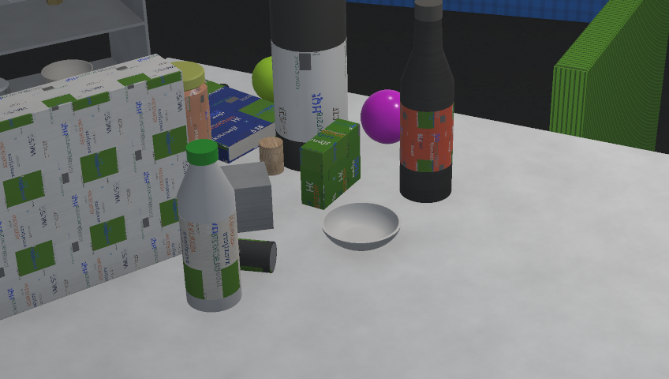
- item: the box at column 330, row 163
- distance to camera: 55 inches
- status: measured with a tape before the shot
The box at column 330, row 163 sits 55 inches from the camera.
